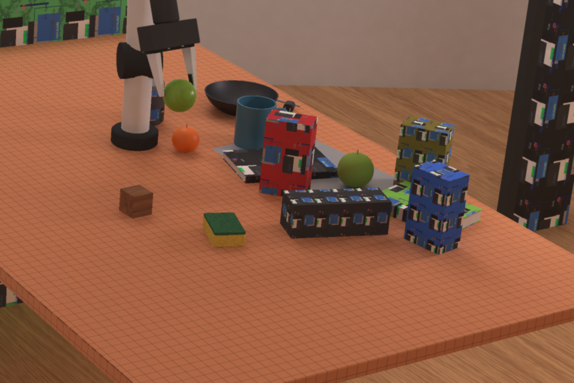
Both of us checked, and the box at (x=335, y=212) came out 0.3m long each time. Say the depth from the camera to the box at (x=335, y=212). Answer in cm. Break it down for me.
Physical size = 30.0 cm (given)
Edge pixels: (280, 214), (391, 211)
Apparent size = √((391 − 280)² + (214 − 211)²) = 111 px
Focal length ≈ 1750 px
Depth = focal length × physical size / apparent size = 1750 × 30.0 / 111 = 473.0 cm
